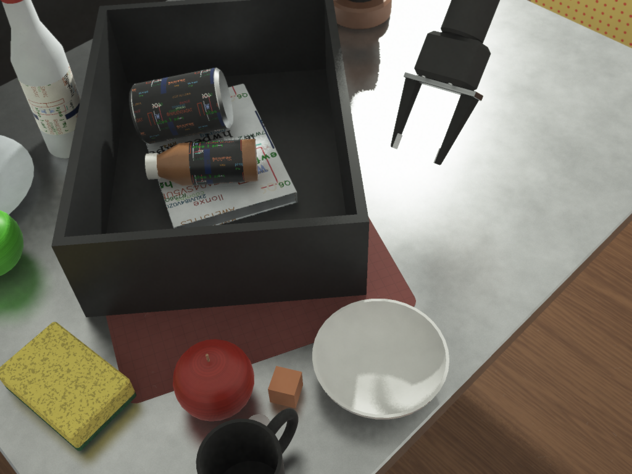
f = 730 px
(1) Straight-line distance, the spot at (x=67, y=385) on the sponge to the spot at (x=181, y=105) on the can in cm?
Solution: Close to 34.6 cm.
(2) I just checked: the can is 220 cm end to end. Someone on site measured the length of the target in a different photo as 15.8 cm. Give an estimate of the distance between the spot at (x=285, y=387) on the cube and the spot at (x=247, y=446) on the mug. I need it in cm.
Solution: That's roughly 7.1 cm.
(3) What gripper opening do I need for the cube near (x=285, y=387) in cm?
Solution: 2.9 cm
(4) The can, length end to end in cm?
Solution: That 220 cm doesn't fit this picture. I'd estimate 11.9 cm.
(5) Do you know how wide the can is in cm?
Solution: Just about 7.1 cm.
